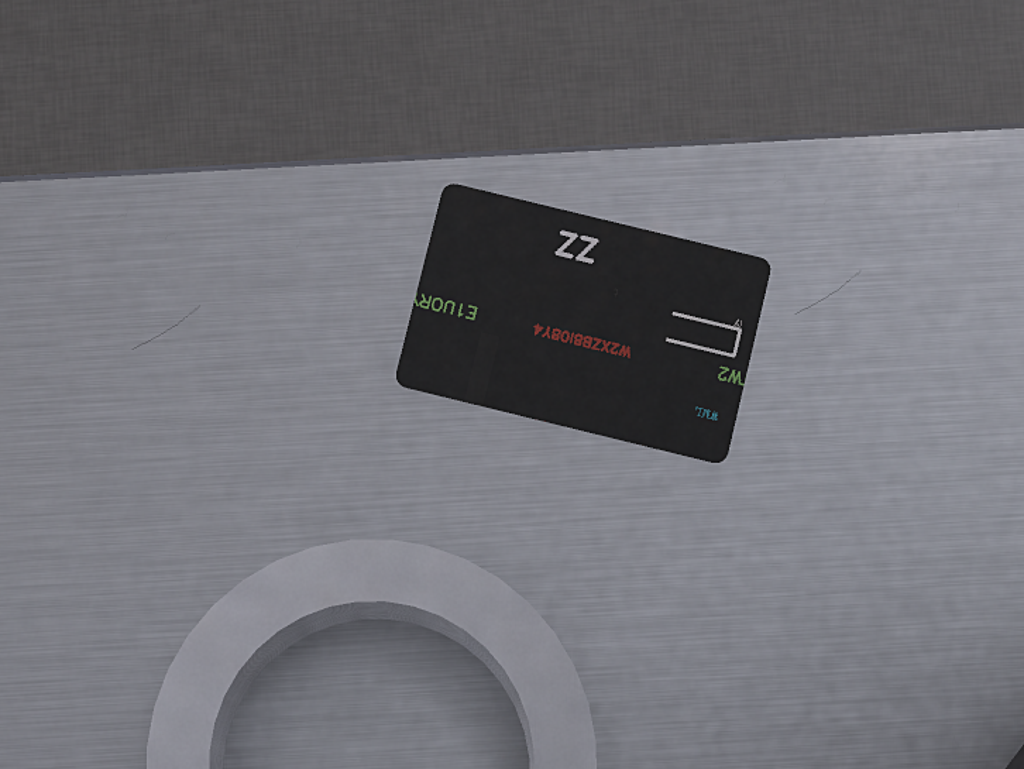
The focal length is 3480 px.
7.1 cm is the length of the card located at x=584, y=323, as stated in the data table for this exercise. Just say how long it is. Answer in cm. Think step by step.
Actual span = 7.1 cm (given)
So the length is 7.1 cm.
